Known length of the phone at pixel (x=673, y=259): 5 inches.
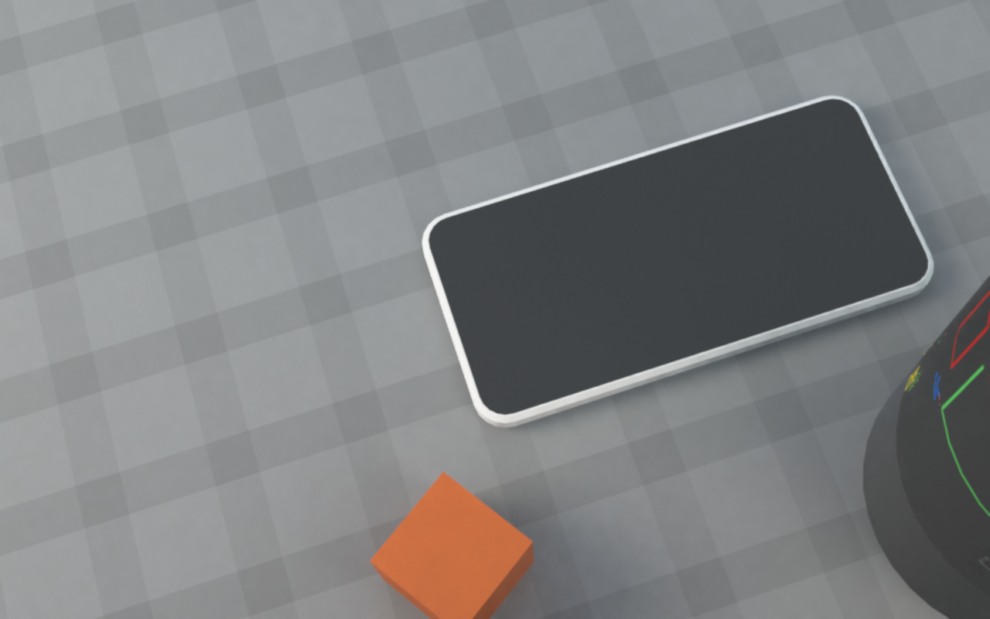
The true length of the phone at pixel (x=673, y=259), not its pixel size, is 5 inches.
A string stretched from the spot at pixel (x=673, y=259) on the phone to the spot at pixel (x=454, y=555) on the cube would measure 4 inches.
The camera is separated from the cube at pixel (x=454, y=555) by 12 inches.
